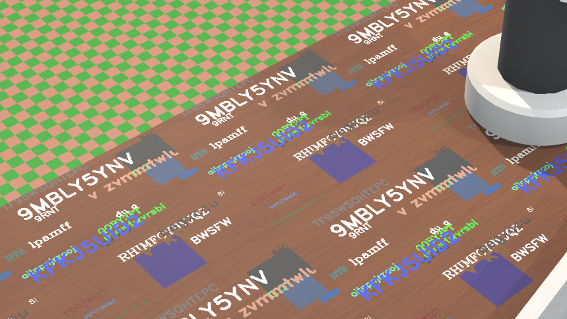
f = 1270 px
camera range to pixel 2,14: 211.2 centimetres
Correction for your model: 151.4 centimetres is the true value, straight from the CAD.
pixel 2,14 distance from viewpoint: 151.4 centimetres
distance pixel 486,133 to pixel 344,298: 14.2 centimetres
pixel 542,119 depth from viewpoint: 66 centimetres
